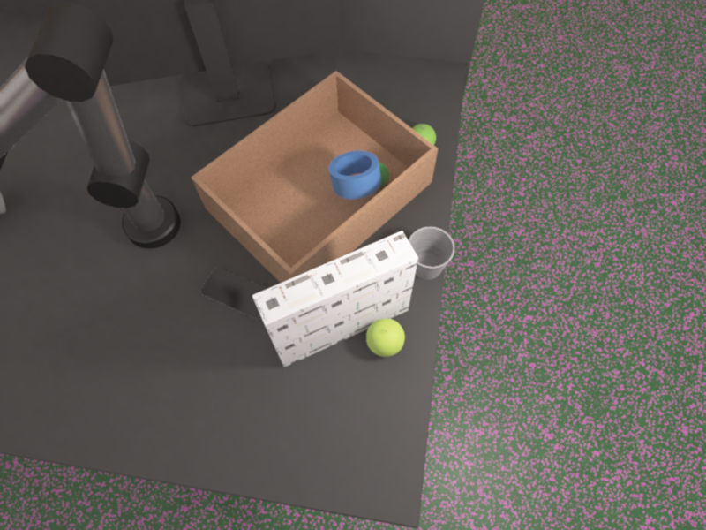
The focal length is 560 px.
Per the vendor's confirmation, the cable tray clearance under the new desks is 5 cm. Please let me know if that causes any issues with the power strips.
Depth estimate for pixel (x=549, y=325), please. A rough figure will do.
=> 182 cm
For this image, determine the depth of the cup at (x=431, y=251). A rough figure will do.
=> 116 cm
